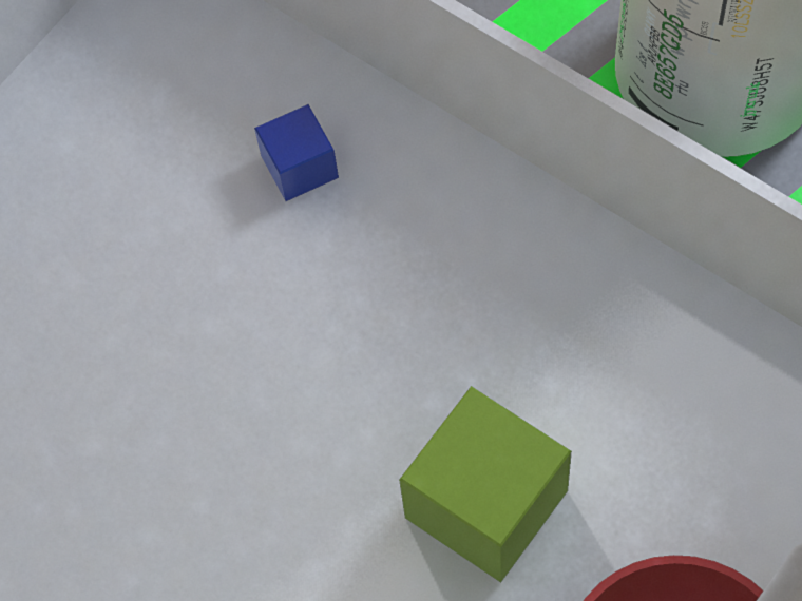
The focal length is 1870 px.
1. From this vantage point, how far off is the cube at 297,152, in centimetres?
Approx. 70.7 cm.
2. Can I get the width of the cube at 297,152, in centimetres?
Approx. 2.5 cm.
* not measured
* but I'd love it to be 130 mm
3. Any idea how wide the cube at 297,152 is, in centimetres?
Approx. 2.5 cm.
